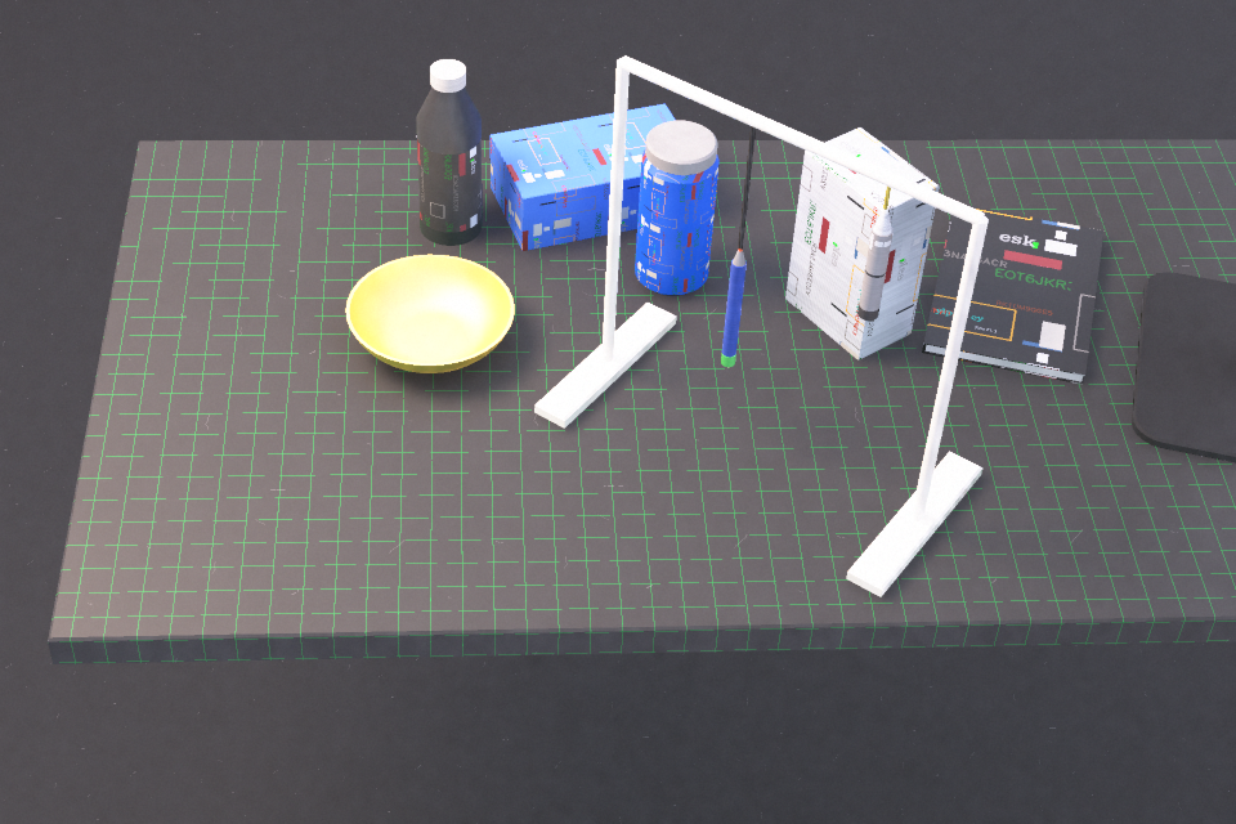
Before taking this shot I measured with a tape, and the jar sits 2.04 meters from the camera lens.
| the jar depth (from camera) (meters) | 2.04 |
